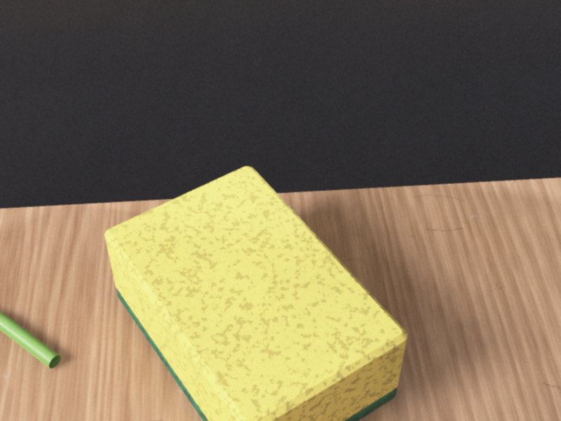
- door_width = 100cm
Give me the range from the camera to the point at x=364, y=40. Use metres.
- 0.45 meters
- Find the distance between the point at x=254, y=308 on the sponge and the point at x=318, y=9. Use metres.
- 0.187 meters
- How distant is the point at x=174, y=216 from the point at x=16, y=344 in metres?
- 0.081 meters
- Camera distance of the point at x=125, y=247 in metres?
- 0.325 meters
